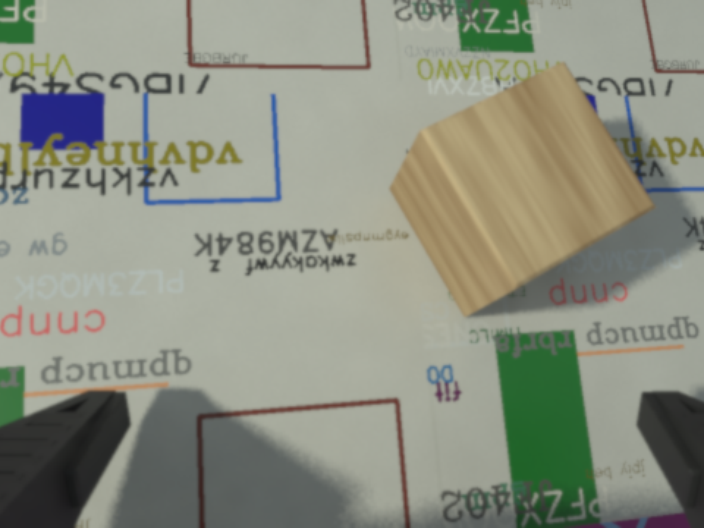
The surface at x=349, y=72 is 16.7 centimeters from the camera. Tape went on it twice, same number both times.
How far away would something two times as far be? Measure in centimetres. 33.4
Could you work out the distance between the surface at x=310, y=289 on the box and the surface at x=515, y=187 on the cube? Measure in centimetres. 5.1
